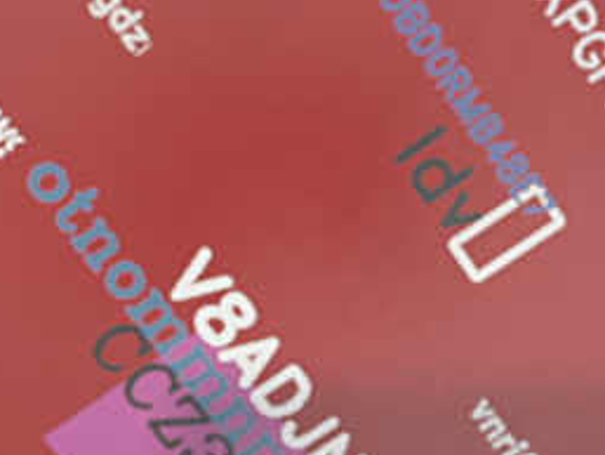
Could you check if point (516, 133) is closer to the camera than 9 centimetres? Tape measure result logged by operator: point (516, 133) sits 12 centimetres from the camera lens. nope
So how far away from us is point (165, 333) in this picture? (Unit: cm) 12.5
